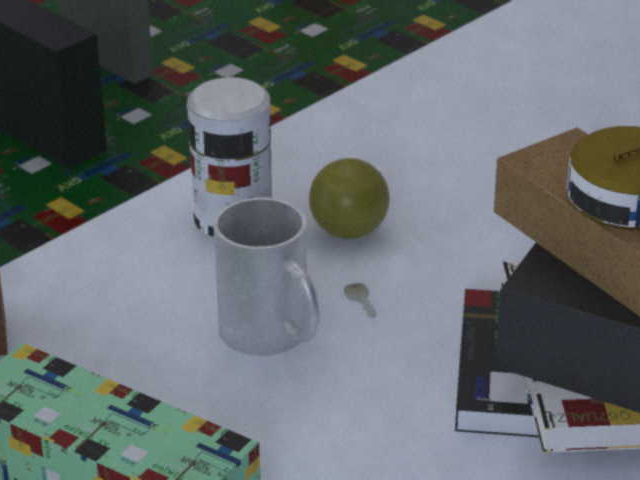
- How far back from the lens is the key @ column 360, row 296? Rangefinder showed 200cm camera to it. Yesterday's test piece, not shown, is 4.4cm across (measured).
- 200cm from the camera.
